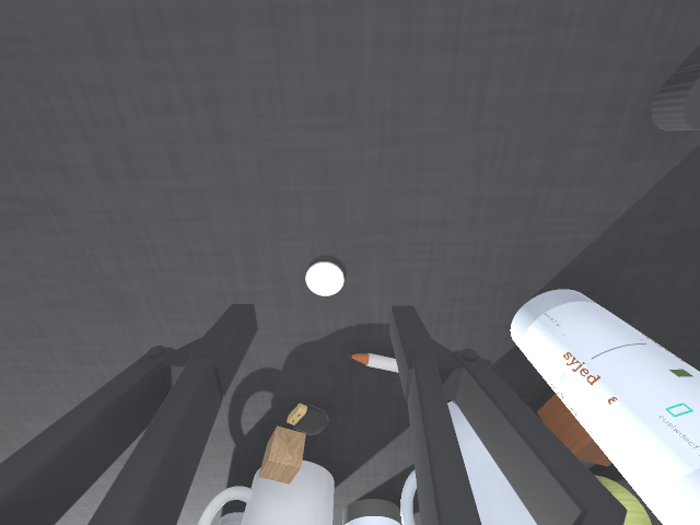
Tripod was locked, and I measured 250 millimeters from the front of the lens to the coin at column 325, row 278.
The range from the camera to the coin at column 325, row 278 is 250 millimeters.
